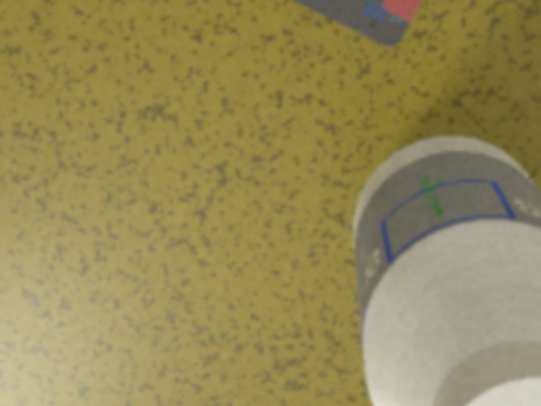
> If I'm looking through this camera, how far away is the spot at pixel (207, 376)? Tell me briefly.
10.9 inches, roughly.
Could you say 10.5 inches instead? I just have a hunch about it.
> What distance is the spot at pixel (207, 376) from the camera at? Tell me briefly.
Estimated at 10.9 inches.
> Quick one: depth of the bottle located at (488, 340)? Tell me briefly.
About 6.5 inches.
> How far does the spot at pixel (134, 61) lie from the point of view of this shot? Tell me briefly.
It's about 9.9 inches away.
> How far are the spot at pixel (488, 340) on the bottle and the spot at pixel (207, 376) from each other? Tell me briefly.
It's about 5 inches.
